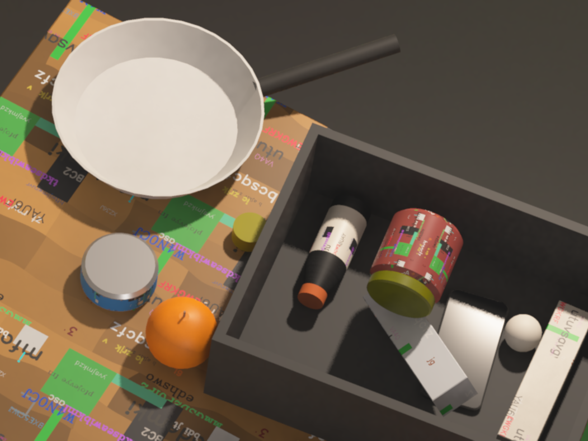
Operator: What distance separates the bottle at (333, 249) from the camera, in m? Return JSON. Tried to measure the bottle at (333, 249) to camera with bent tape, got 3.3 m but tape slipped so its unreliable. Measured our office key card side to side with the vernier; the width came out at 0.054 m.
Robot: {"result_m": 3.73}
